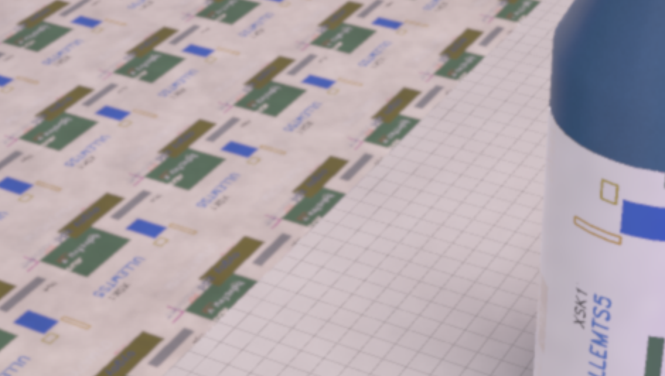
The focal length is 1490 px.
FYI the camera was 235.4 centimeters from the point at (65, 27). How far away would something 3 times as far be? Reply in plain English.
It works out to 706.2 centimeters.
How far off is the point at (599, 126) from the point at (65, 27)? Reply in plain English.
Straight line: 211.6 centimeters.
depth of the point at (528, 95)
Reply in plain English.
The depth is 52.1 centimeters.
